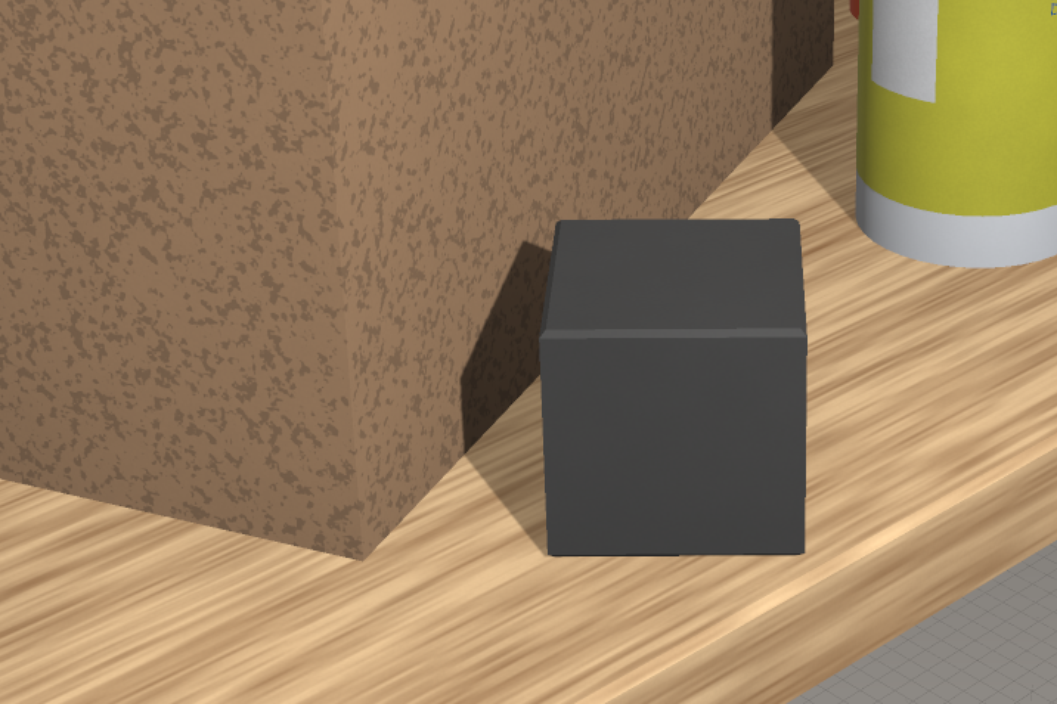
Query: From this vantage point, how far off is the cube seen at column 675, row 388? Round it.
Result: 0.5 metres or so.
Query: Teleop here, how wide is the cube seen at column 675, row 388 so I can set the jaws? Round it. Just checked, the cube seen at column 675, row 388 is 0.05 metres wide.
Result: 0.05 metres wide.
